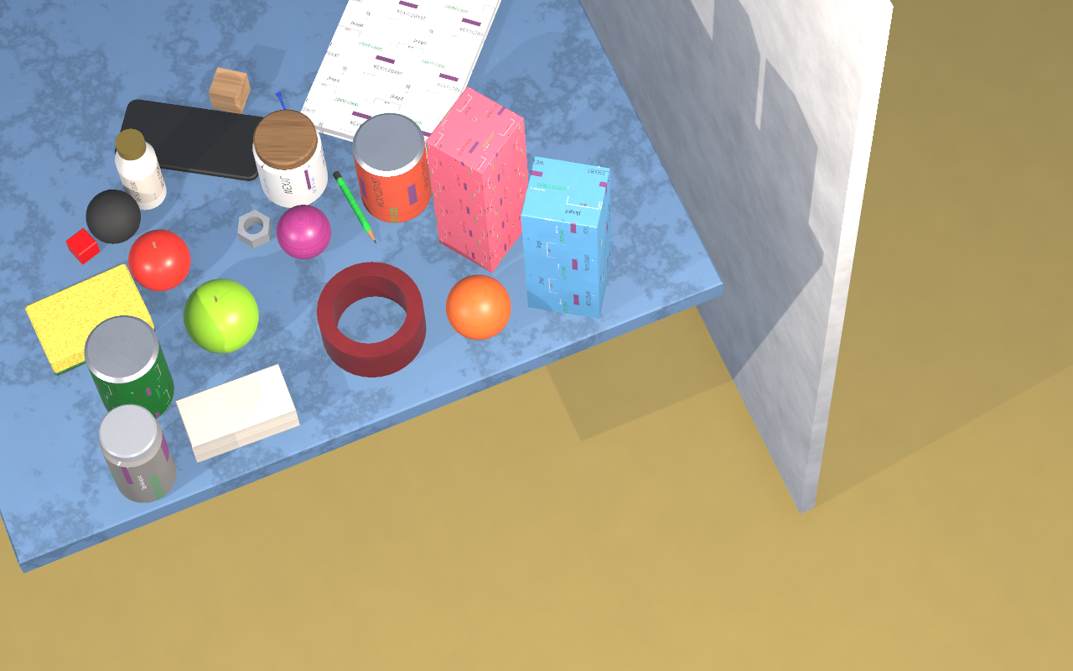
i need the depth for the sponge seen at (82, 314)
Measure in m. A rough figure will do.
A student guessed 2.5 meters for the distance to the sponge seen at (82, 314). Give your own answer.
Seen from the camera, the sponge seen at (82, 314) lies at a depth of 2.8 meters.
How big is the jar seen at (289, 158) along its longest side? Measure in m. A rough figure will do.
Along its longest axis, the jar seen at (289, 158) measures 0.1 meters.
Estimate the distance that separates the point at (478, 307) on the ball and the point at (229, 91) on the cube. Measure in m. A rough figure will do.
Measured point to point, the point at (478, 307) on the ball and the point at (229, 91) on the cube are 0.4 meters apart.
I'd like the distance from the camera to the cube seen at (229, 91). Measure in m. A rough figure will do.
The distance between the lens and the cube seen at (229, 91) is 3 meters.
